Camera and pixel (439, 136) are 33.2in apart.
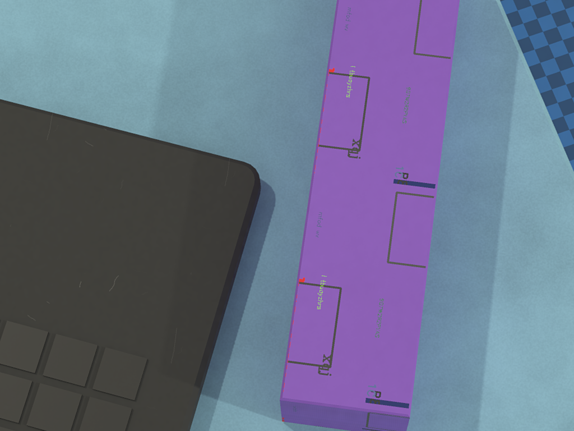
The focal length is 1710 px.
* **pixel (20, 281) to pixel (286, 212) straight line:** 5.6in
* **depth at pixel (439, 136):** 33.2in
